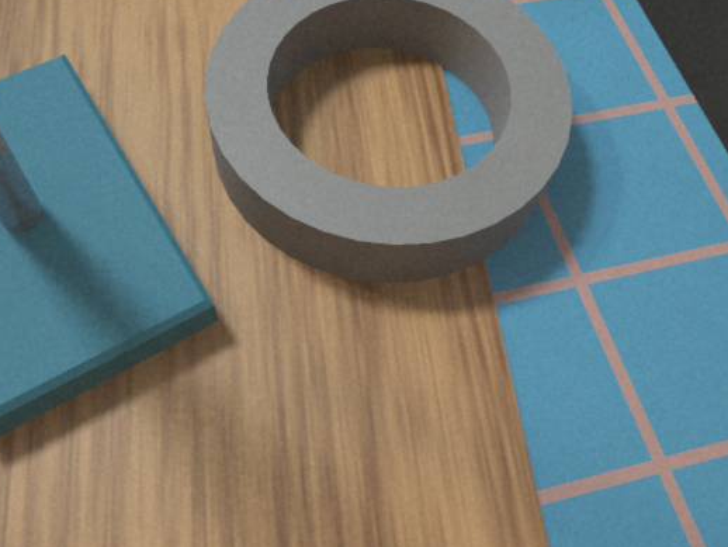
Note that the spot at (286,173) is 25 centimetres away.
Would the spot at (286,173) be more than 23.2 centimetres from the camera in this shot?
Yes
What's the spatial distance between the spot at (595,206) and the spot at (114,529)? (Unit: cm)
20.4 centimetres
